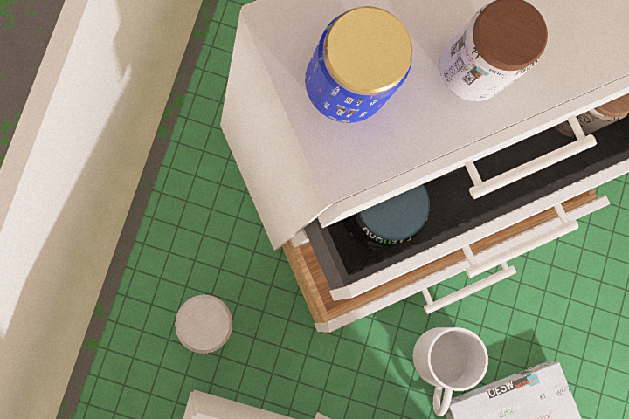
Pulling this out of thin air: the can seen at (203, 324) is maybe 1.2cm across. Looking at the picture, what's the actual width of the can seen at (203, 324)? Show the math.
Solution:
Depth ≈ 147.6 cm
Edges: (176, 324), (231, 324)
Size in the image = 231 - 176 = 55 px
Focal length ≈ 1140 px
Physical size = depth · size in the image / focal length = 147.6 · 55 / 1140 = 7.1 cm
